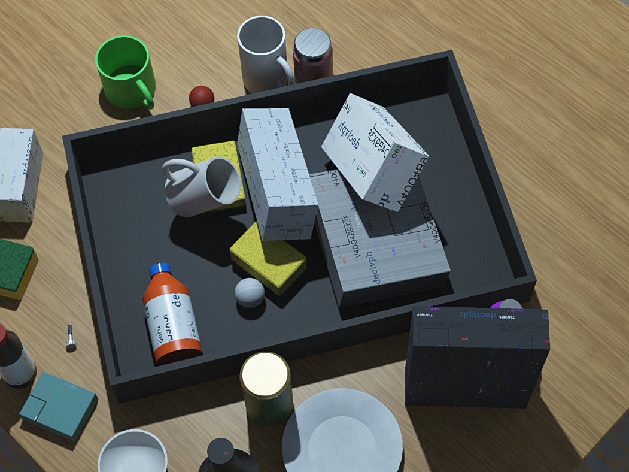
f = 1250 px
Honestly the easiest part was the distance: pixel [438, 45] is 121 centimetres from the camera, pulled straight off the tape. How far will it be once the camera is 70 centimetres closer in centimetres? 51 centimetres.
